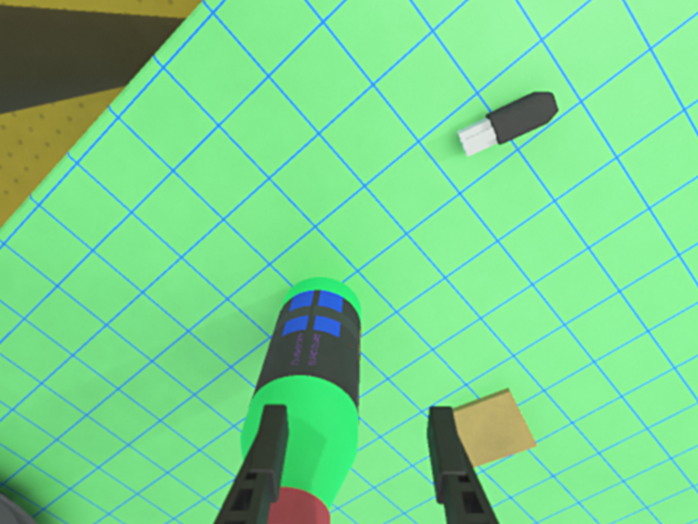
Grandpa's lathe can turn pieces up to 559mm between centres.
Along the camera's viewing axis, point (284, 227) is 257mm out.
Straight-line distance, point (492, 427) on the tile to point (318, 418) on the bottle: 174mm.
